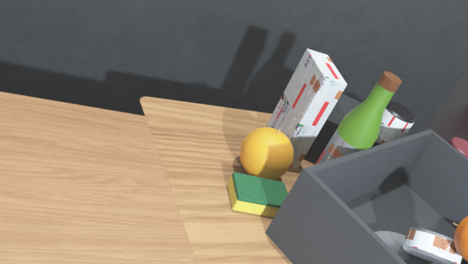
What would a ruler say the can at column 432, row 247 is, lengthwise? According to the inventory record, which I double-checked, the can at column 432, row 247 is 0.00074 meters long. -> It looks closer to 0.081 meters, so I'd double-check that 0.00074 meters.
